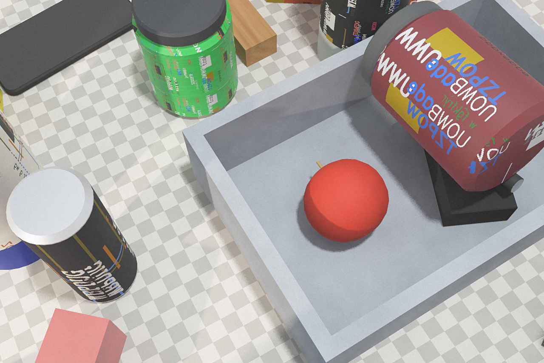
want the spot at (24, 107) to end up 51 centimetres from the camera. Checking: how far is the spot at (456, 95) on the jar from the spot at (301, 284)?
18.6 centimetres
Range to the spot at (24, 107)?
55.4 centimetres
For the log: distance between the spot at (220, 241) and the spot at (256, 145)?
8.7 centimetres
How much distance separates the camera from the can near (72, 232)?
35.5 centimetres
